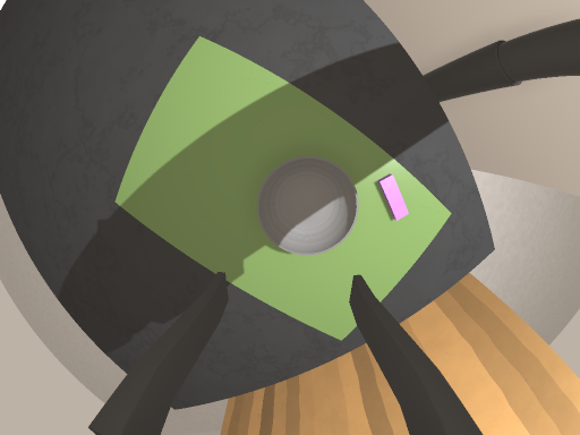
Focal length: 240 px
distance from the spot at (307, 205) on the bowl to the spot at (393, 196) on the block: 12.5 centimetres
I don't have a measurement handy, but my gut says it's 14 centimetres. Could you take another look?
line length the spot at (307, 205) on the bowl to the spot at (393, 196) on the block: 12.5 centimetres
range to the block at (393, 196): 32.1 centimetres
